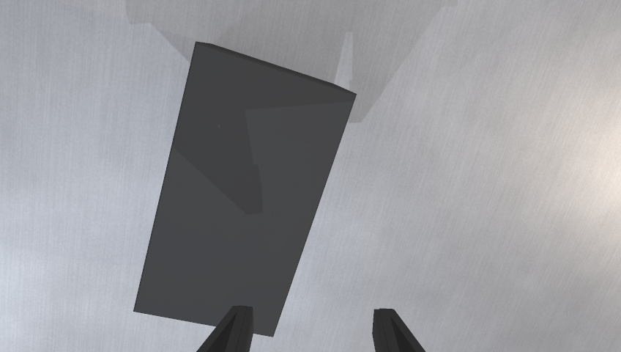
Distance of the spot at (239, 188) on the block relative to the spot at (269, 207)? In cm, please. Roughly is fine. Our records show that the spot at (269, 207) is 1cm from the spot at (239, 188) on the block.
1cm
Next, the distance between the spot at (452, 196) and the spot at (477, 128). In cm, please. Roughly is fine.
~3cm
